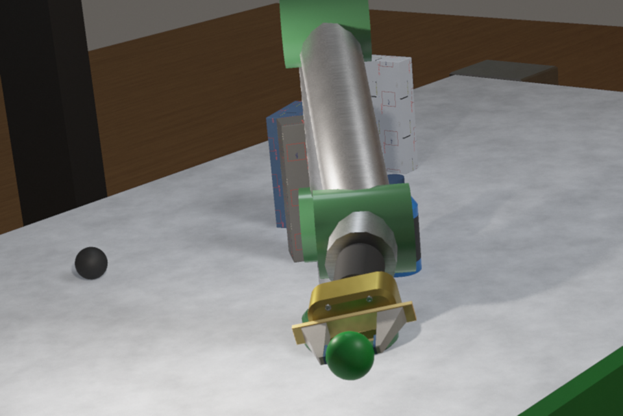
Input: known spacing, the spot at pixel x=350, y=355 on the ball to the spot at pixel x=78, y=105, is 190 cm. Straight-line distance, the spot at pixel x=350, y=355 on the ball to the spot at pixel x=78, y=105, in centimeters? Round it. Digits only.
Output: 190
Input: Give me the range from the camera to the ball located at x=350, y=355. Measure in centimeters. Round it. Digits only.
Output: 91
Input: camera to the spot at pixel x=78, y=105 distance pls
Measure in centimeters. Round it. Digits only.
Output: 273
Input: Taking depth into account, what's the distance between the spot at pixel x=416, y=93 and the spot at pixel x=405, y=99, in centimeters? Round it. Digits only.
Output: 47
